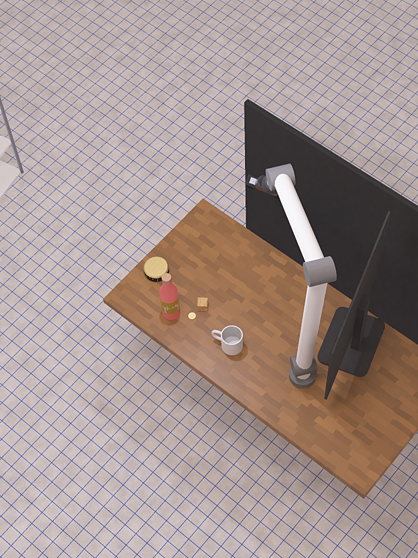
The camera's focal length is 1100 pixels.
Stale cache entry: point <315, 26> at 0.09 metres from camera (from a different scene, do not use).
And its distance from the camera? about 5.24 metres
